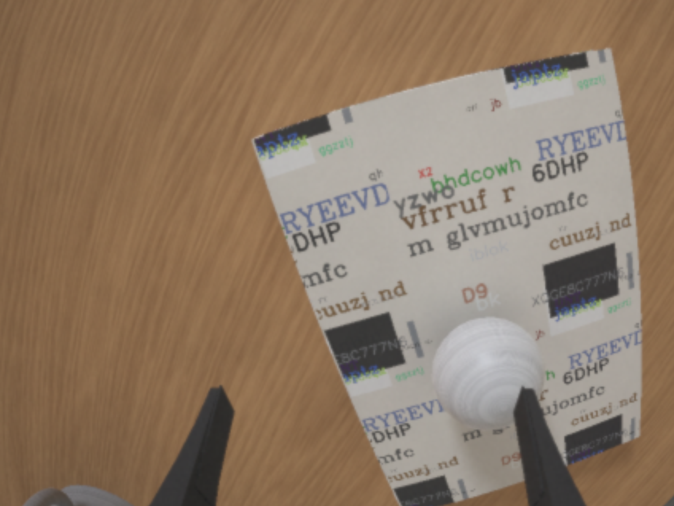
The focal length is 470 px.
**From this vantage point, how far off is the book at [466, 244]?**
About 171 millimeters from the camera.

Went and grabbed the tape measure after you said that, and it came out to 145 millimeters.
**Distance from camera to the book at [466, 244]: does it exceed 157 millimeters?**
No

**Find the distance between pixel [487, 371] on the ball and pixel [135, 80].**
I get 144 millimeters.

